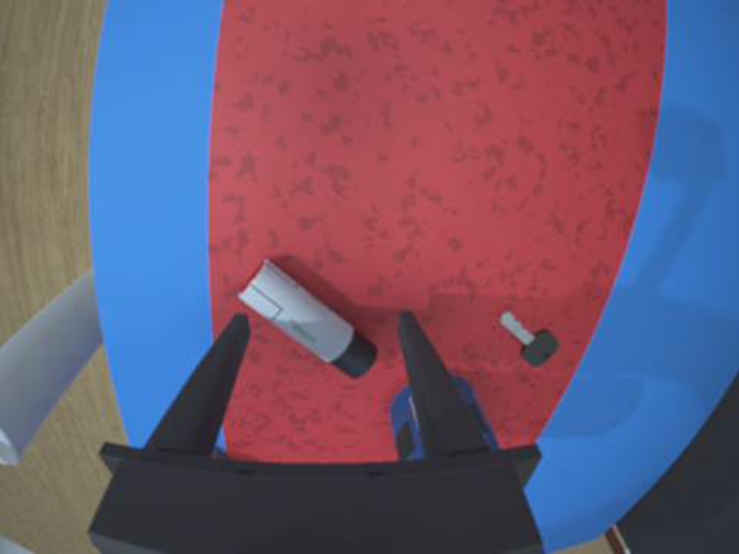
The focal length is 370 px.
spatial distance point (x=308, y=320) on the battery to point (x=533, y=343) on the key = 0.132 meters
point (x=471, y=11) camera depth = 0.127 meters
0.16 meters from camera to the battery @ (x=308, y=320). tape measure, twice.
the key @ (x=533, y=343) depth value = 0.202 meters
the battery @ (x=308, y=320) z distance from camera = 0.16 meters
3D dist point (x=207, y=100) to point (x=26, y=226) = 1.27 meters
